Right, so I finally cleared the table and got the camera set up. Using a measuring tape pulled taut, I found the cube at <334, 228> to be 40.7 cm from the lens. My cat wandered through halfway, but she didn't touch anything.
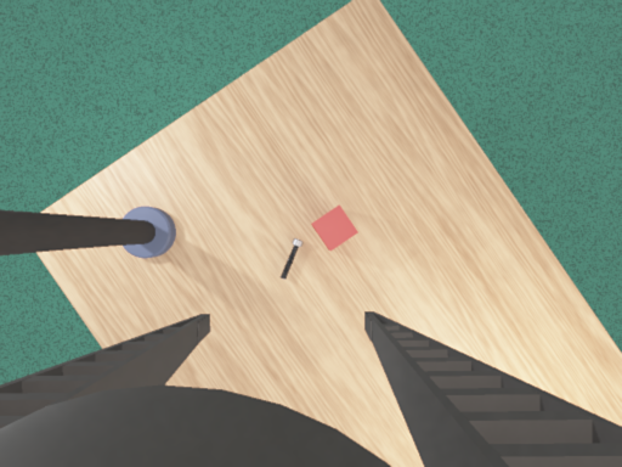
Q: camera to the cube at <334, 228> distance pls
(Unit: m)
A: 0.407 meters.
